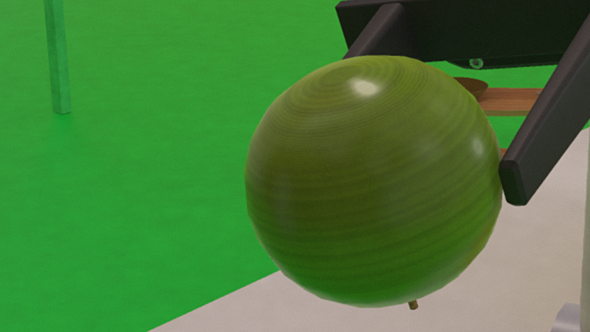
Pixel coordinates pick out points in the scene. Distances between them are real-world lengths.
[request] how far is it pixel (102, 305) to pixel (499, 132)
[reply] The straight-line distance between pixel (102, 305) and pixel (499, 132) is 1389 millimeters.
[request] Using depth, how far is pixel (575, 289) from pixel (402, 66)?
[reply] As the crow flies, pixel (575, 289) to pixel (402, 66) is 745 millimeters.
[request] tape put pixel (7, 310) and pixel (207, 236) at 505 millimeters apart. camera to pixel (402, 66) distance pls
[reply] The distance from the camera to pixel (402, 66) is 339 millimeters.
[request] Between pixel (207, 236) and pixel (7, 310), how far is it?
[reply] Going straight from pixel (7, 310) to pixel (207, 236) covers 505 millimeters.
